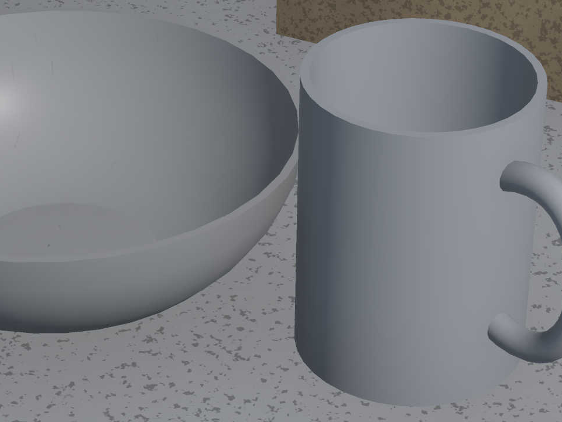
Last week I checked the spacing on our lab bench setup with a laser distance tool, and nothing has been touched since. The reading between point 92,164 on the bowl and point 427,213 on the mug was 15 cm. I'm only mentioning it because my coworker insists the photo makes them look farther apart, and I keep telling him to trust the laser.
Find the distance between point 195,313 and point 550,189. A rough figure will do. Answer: Approx. 12 cm.
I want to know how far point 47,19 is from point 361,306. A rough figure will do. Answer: Approx. 16 cm.
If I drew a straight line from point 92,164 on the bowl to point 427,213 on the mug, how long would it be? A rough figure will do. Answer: 15 cm.
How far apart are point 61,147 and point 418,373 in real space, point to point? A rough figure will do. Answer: Approx. 15 cm.
